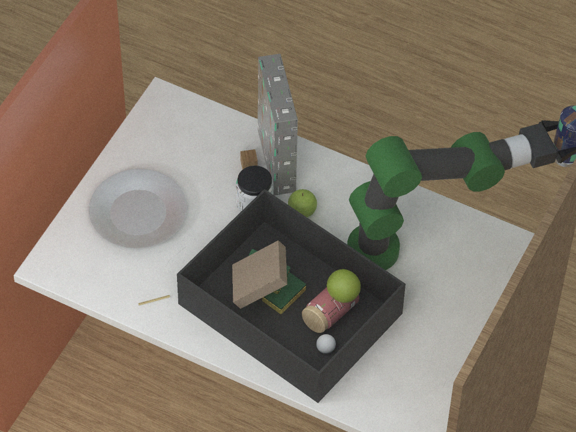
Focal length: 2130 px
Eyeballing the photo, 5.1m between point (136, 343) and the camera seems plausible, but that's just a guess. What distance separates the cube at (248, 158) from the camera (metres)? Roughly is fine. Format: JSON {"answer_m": 4.9}
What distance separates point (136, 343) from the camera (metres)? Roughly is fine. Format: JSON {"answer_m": 5.6}
